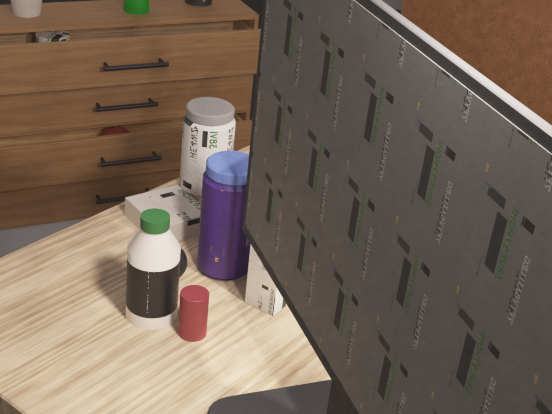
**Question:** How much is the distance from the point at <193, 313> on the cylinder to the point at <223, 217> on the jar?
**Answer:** Roughly 12.5 centimetres in a straight line.

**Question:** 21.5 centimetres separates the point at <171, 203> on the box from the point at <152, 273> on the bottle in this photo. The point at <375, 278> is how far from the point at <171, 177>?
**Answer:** I get 160.6 centimetres.

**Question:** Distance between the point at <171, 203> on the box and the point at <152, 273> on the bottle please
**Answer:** It comes to 21.5 centimetres.

